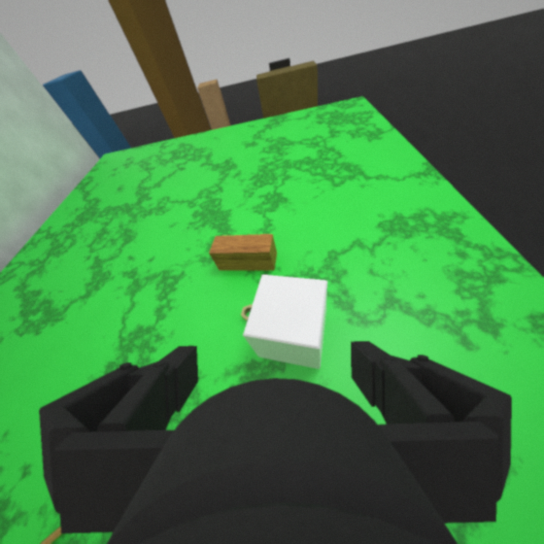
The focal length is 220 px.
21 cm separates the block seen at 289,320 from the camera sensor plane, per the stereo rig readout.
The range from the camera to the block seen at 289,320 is 21 cm.
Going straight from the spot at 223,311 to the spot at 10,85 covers 84.2 cm.
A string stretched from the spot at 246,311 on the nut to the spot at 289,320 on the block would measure 10.4 cm.
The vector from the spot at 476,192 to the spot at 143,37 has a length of 205.5 cm.
